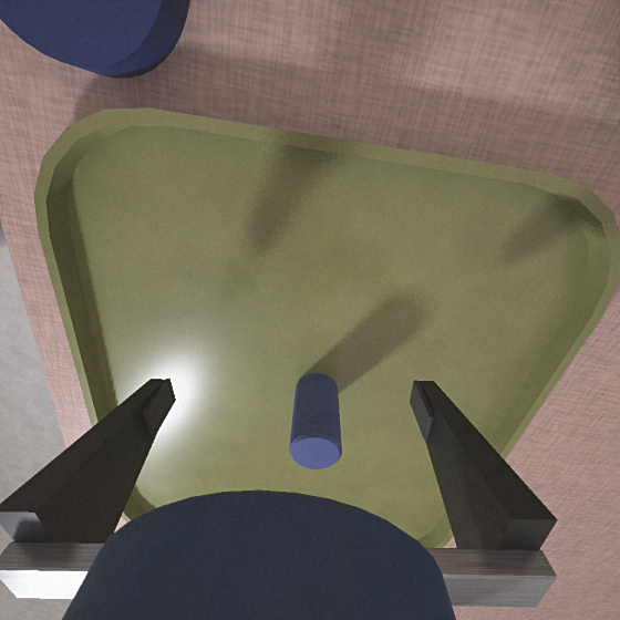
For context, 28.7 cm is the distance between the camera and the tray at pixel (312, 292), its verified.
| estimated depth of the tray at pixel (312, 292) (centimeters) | 28.7 |
